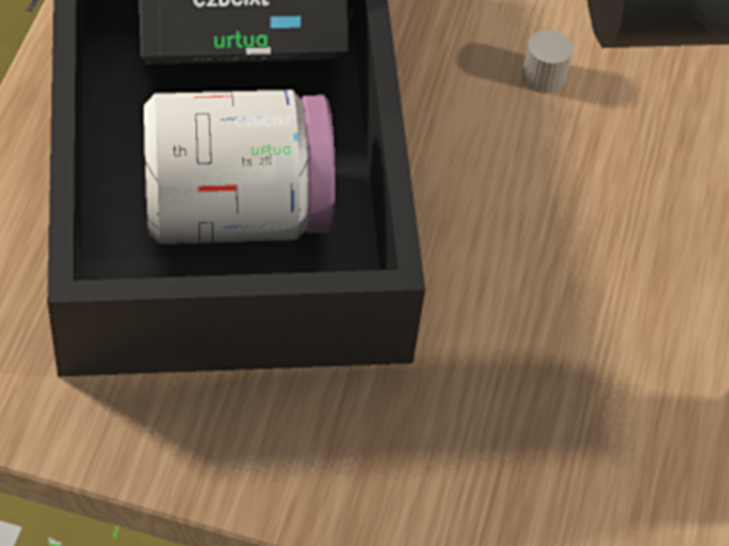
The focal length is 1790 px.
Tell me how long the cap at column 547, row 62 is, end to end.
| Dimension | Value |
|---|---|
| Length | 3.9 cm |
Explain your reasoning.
True span ≈ 3.9 cm (given)
Answer: 3.9 cm
